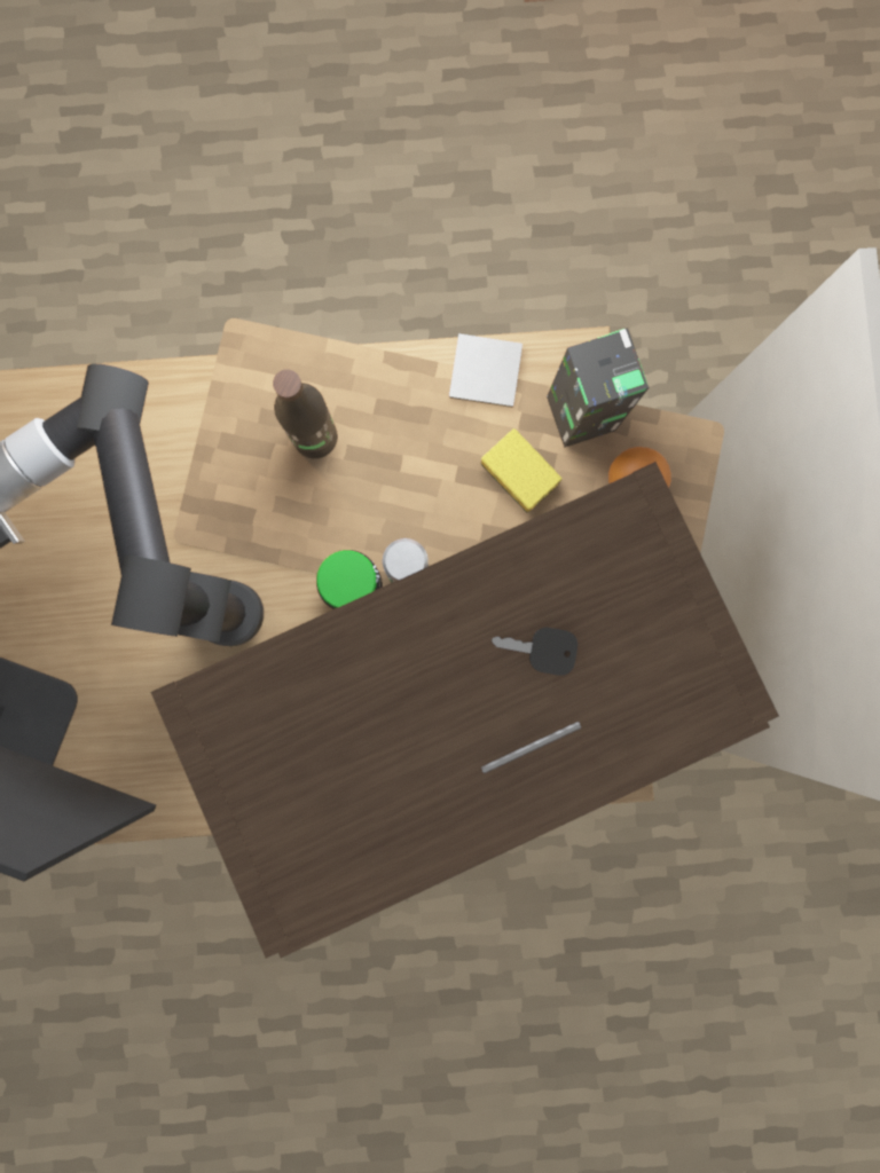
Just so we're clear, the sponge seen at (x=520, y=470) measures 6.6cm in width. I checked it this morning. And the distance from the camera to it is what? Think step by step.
True size ≈ 6.6 cm (given)
Opposite edges: (502, 487), (538, 453)
Size in pixels = sqrt((538 - 502)^2 + (487 - 453)^2) = 50 px
Focal length ≈ 910 px
Depth = focal length * true size / size in pixels = 910 * 6.6 / 50 = 120.1 cm
